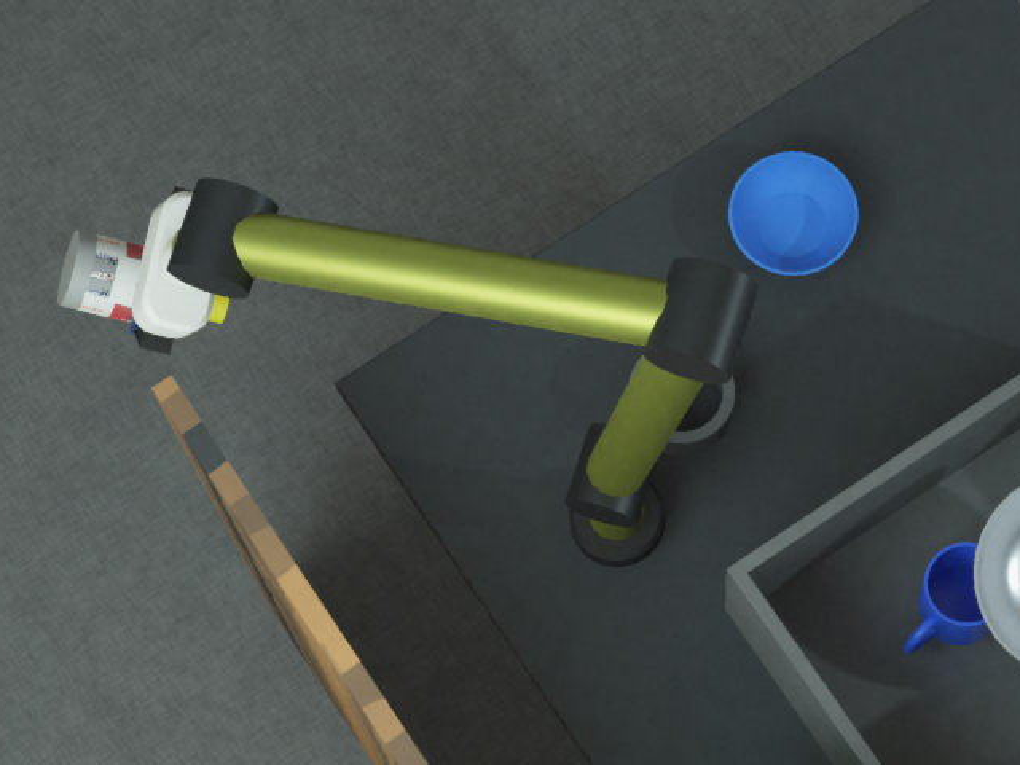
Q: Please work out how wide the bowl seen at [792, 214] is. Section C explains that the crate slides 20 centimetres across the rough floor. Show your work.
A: Distance ≈ 348.9 cm
Opposite edges: (748, 169), (837, 258)
Span in pixels = √((837 − 748)² + (258 − 169)²) = 126 px
Focal length ≈ 3780 px
Real span = distance × span in pixels ÷ focal length = 348.9 × 126 ÷ 3780 = 11.6 cm
